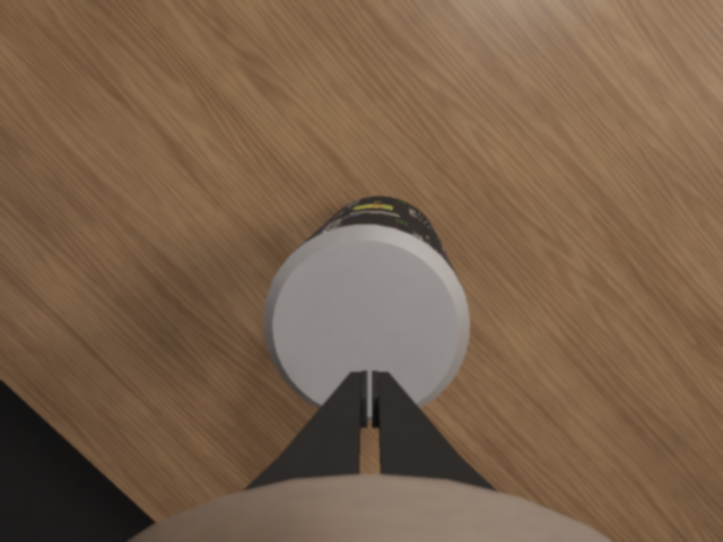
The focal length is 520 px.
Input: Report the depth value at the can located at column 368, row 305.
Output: around 159 mm
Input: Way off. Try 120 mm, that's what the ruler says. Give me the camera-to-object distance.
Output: 120 mm
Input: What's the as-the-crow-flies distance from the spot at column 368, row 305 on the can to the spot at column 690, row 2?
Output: around 167 mm
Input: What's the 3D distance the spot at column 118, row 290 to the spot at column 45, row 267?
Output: around 33 mm
